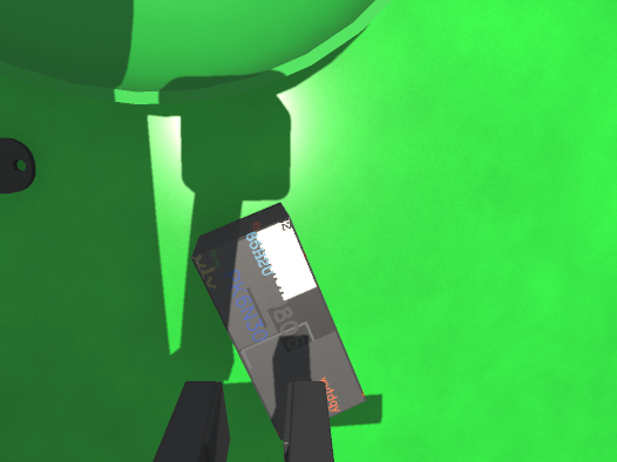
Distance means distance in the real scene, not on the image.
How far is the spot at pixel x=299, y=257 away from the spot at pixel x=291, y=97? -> 2.4 in or so.
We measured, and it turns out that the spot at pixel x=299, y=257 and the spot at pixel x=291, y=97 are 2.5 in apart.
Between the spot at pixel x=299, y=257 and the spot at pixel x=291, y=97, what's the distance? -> I get 2.5 in.
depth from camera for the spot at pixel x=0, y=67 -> That's 4.8 in.
